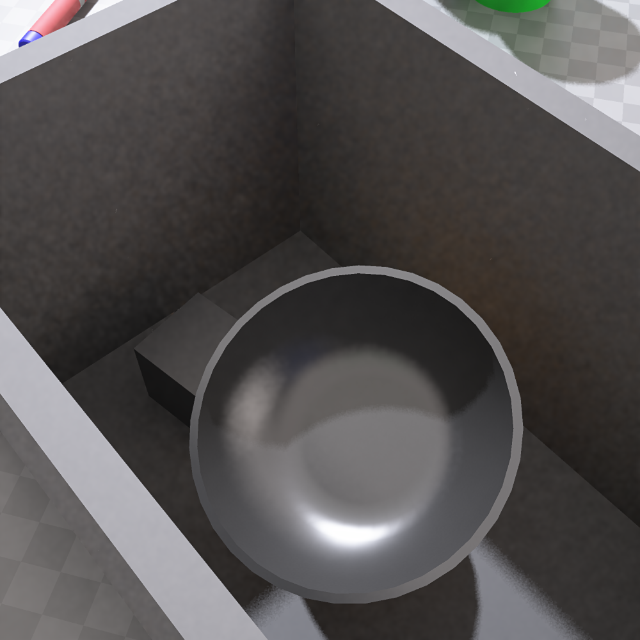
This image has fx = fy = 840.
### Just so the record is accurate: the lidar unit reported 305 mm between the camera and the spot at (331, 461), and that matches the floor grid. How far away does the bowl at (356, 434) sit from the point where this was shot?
It's 306 mm away.

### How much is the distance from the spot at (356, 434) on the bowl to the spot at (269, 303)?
It comes to 57 mm.

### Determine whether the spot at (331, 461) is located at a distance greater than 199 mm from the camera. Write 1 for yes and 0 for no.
1

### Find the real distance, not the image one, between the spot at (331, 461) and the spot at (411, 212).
I get 124 mm.

